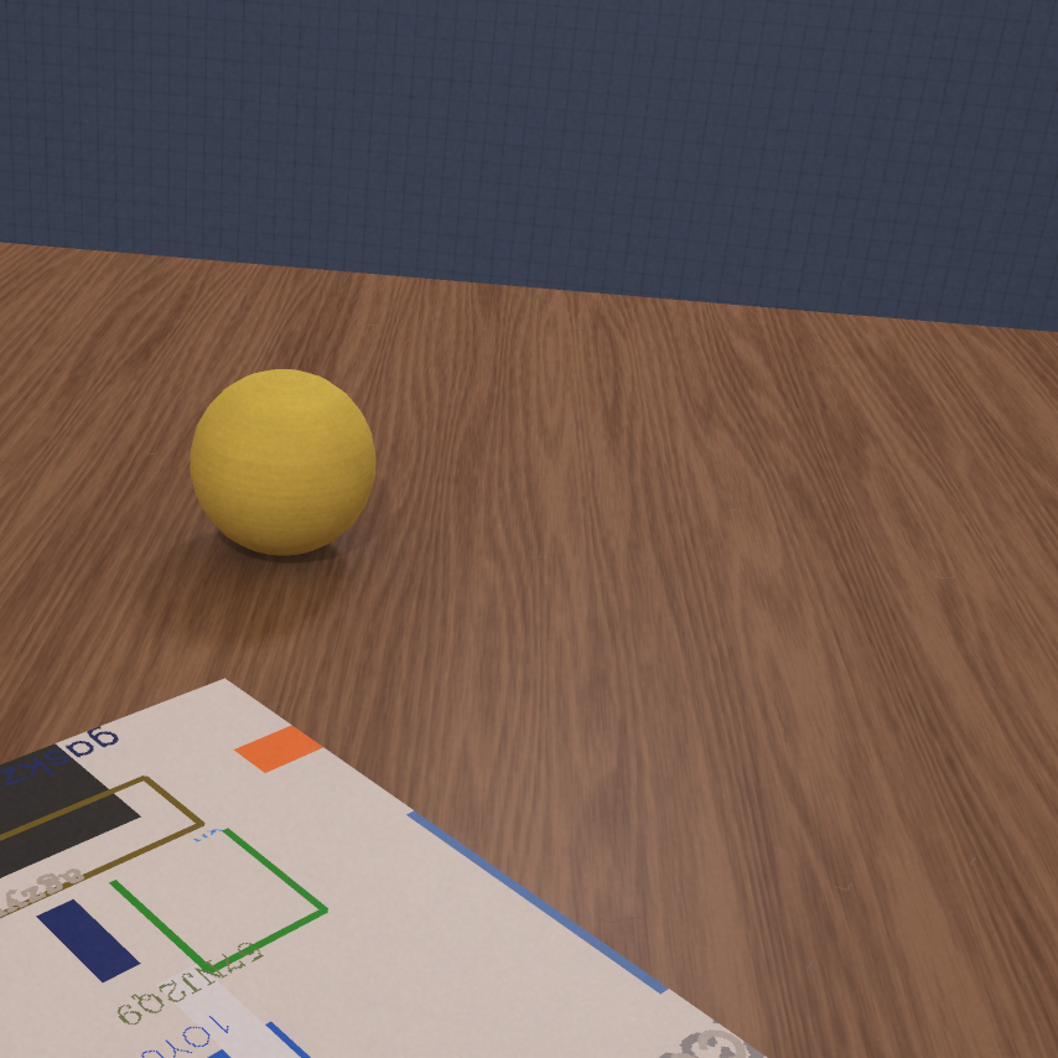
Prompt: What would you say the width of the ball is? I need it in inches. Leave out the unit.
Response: 1.6

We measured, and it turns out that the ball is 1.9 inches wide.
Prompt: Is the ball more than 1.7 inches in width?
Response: Yes

